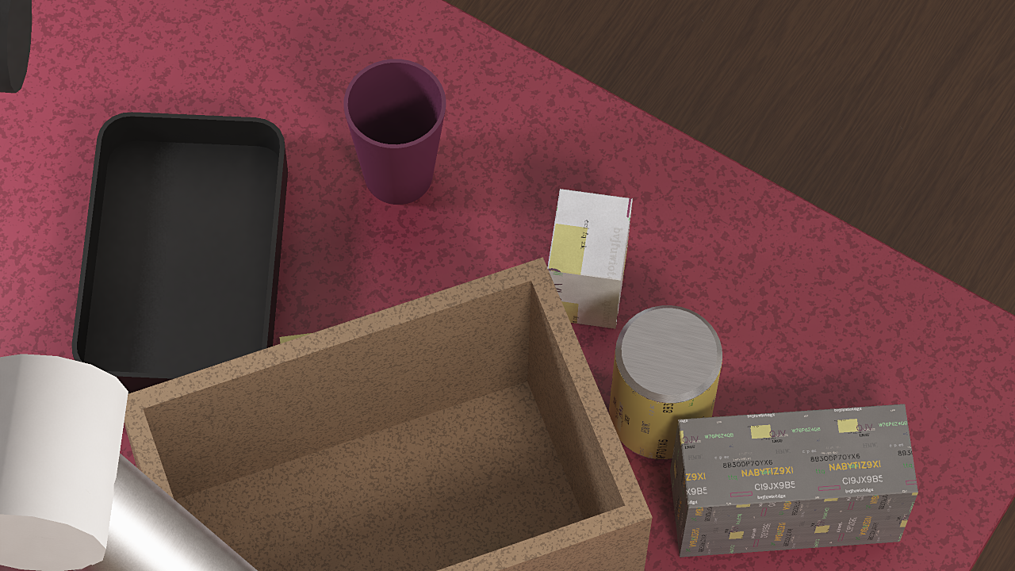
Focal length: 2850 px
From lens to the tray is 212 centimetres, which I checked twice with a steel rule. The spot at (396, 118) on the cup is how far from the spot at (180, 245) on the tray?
approx. 19 centimetres
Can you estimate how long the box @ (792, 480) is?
approx. 17 centimetres
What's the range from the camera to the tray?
212 centimetres
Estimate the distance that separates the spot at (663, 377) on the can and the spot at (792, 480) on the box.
approx. 11 centimetres
